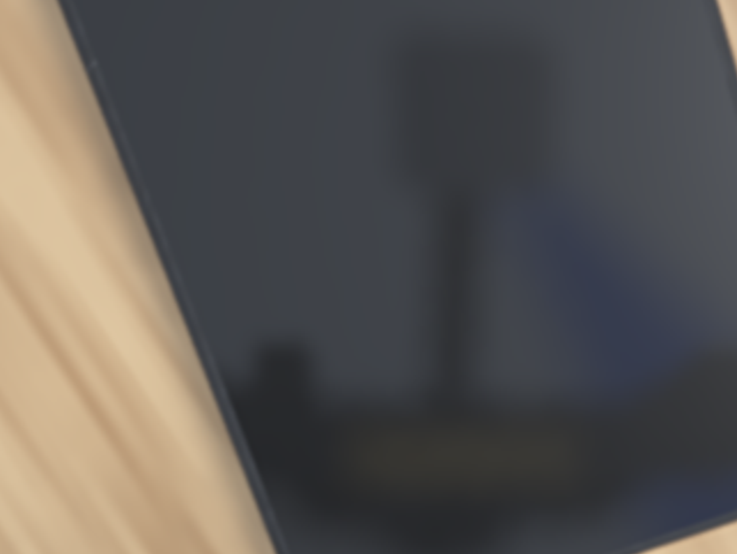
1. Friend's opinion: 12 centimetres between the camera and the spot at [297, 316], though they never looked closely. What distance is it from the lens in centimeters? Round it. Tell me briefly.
15 centimetres from the camera.
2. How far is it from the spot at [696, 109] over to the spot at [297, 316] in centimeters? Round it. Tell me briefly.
It comes to 5 centimetres.
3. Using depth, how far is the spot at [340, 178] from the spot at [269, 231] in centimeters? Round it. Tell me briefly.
Approximately 1 centimetre.
